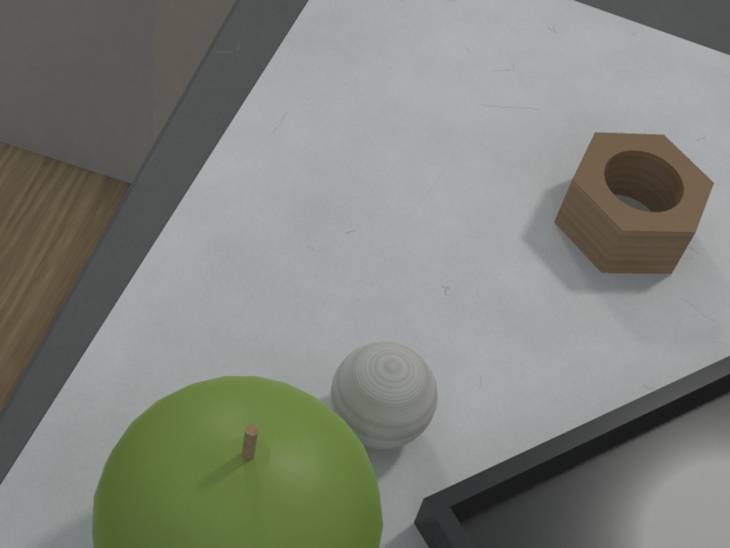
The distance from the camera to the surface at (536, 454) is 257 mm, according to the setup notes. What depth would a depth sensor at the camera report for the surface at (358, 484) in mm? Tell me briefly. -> That's 213 mm.
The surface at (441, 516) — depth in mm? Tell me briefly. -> 245 mm from the camera.
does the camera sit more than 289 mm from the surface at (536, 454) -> No
